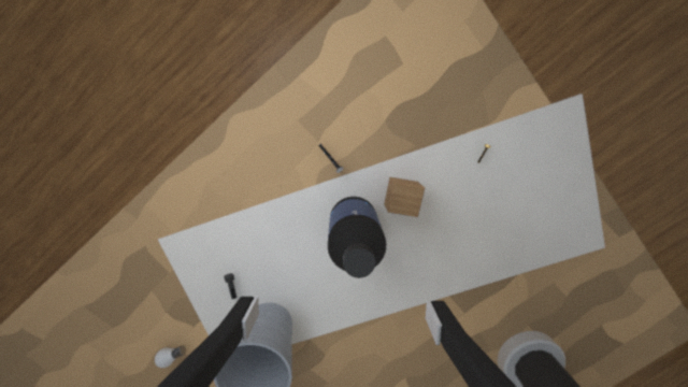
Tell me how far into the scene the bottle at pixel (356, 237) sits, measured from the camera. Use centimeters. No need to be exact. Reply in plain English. The bottle at pixel (356, 237) has a depth from the camera of 31 centimetres.
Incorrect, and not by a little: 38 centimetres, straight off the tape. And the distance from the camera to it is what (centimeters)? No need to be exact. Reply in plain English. The distance between the lens and the bottle at pixel (356, 237) is 38 centimetres.
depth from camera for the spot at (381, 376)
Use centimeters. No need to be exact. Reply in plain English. The depth of the spot at (381, 376) is 59 centimetres.
